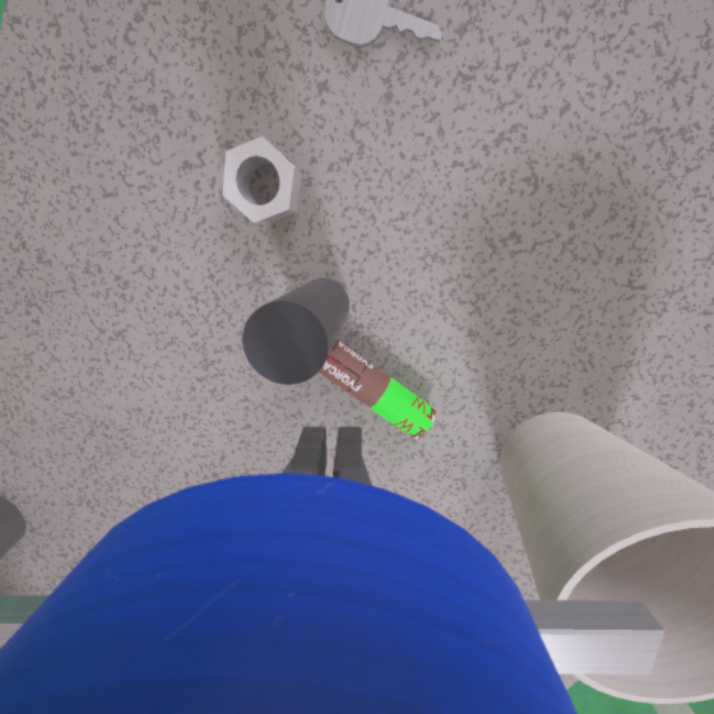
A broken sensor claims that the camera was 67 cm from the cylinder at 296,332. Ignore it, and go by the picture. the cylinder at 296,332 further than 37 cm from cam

No.

